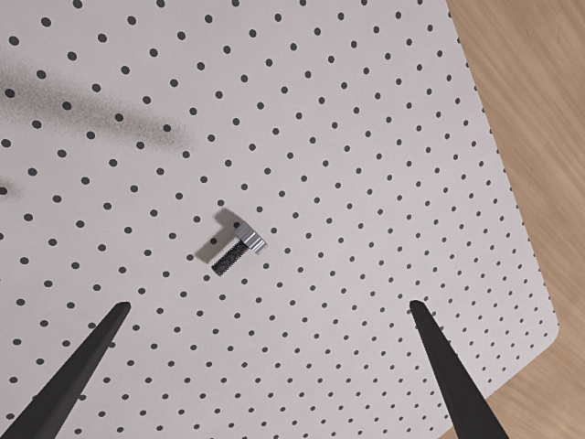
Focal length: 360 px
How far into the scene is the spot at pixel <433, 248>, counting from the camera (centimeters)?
25.3 cm
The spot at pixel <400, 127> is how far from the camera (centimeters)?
22.3 cm
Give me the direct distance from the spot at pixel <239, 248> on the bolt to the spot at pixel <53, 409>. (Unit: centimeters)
11.5 cm
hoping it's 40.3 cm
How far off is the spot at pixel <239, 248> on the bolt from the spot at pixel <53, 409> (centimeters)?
11.5 cm
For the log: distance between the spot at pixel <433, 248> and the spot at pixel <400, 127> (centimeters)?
8.8 cm
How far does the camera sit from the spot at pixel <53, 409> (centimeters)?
9.4 cm
